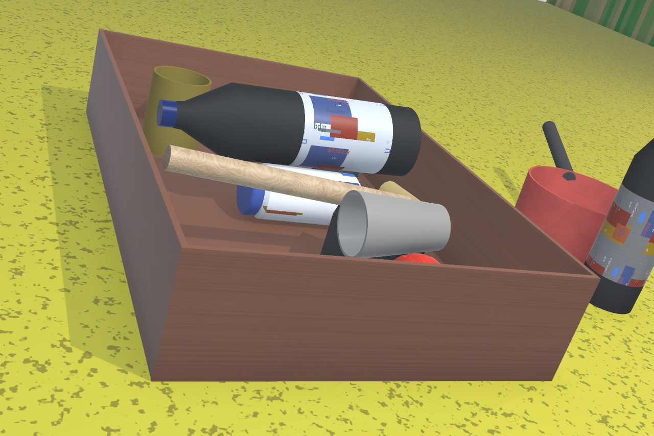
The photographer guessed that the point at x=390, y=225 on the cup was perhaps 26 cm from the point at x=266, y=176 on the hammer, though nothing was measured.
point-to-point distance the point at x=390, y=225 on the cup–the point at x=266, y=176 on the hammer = 13.6 cm
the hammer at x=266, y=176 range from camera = 77.4 cm
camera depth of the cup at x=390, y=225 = 73.5 cm
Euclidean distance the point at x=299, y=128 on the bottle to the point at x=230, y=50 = 85.1 cm
